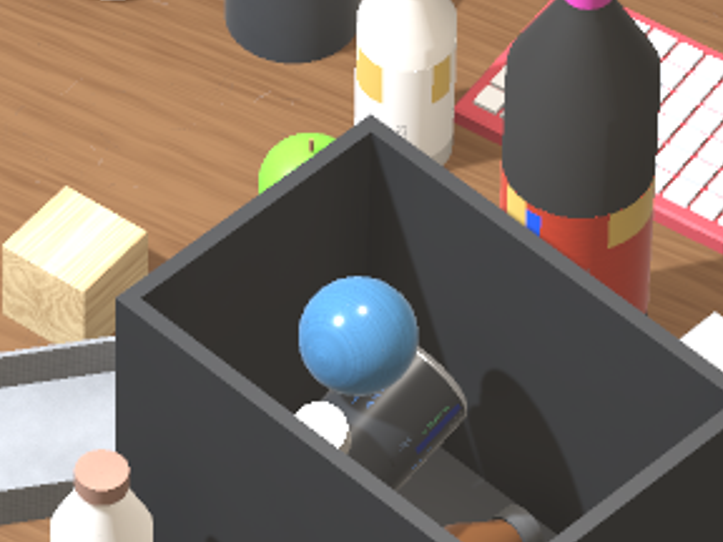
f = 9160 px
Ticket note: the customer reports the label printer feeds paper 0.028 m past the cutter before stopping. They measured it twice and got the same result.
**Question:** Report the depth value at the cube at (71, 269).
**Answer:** 5.27 m

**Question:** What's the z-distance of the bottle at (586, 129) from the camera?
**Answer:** 5.12 m

